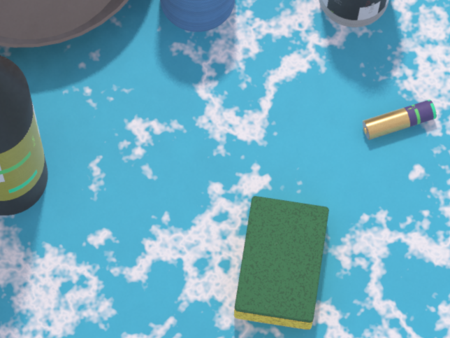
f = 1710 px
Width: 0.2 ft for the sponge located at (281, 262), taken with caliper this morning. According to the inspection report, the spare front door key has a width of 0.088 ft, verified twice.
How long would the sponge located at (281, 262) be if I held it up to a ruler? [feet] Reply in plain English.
It's 0.3 ft long.
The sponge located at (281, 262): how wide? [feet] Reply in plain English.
0.2 ft wide.
